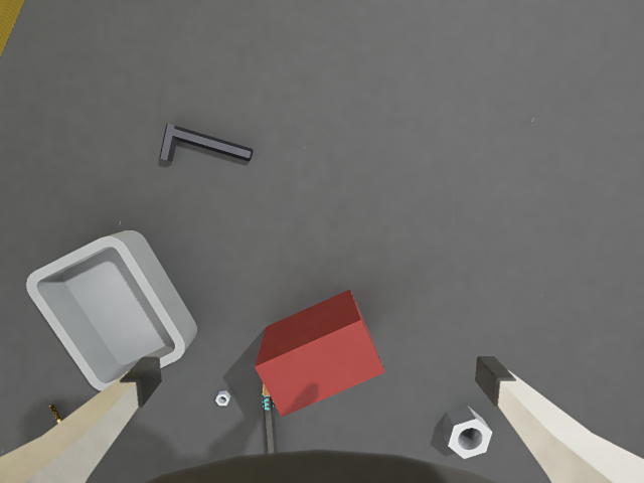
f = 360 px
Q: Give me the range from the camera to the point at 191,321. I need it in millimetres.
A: Around 275 mm.
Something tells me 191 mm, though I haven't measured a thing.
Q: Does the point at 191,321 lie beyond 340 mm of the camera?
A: Nope.
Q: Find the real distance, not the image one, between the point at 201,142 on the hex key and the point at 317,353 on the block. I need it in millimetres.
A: Around 162 mm.
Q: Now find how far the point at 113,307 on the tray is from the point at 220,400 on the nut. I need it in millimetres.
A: Around 112 mm.
